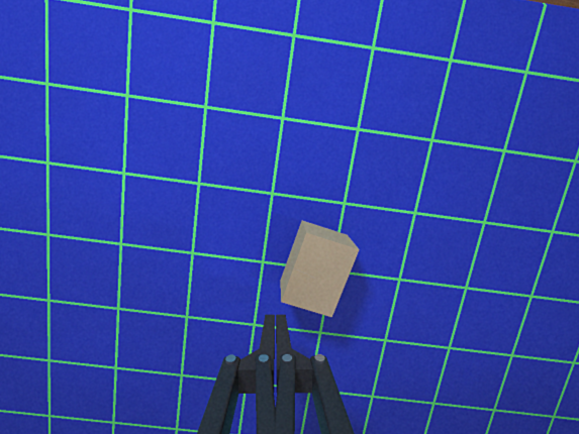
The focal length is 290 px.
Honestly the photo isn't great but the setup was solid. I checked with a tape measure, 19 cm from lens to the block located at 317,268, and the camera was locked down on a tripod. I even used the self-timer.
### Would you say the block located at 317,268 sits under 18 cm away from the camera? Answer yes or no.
No.

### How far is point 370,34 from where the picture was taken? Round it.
About 19 cm.

